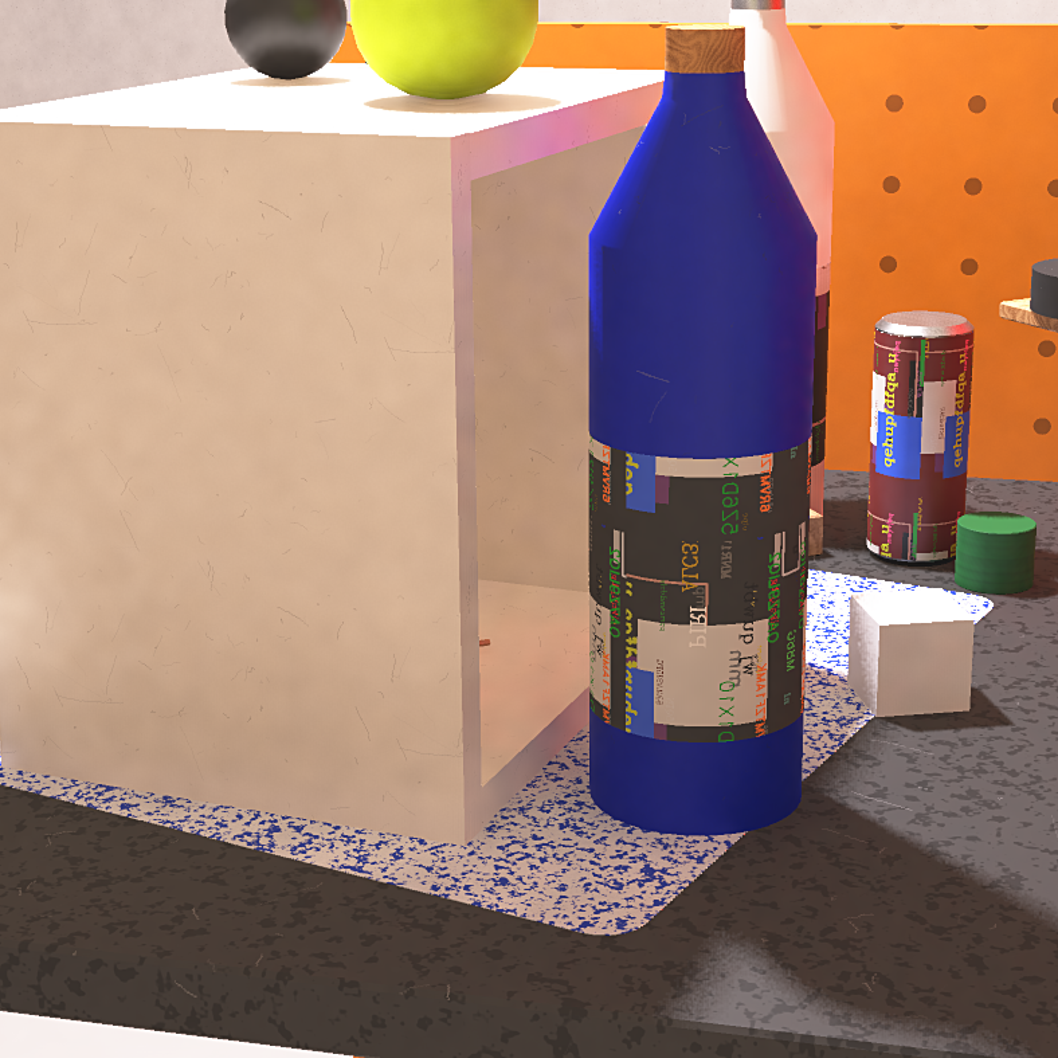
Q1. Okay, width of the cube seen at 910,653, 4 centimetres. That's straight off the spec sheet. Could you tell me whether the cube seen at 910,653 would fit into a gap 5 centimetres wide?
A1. Yes

